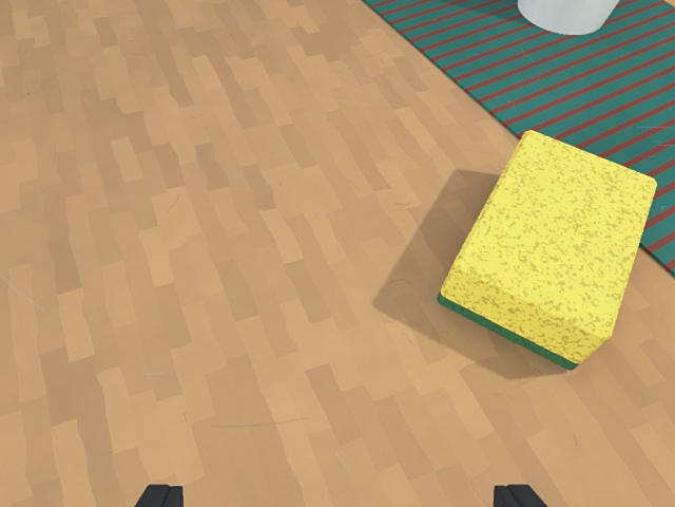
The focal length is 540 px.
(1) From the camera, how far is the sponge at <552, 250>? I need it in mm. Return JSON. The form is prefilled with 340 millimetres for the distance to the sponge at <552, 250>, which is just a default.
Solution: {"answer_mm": 243}
